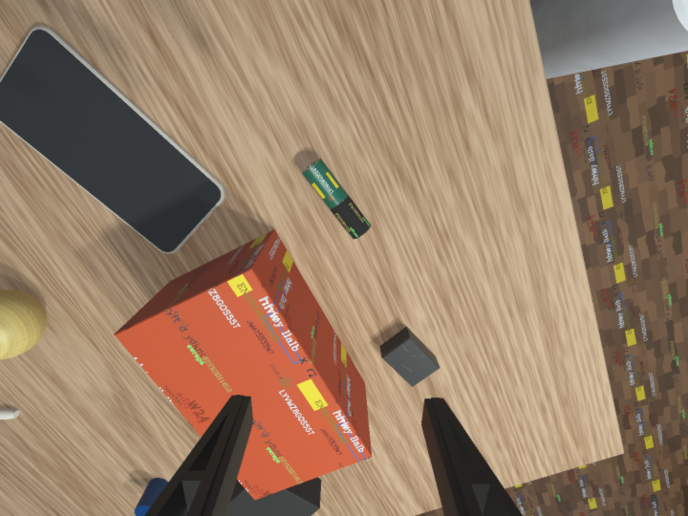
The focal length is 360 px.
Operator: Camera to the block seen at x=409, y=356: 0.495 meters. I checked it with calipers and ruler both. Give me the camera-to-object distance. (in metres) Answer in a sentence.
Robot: The block seen at x=409, y=356 is at a depth of 0.495 meters.
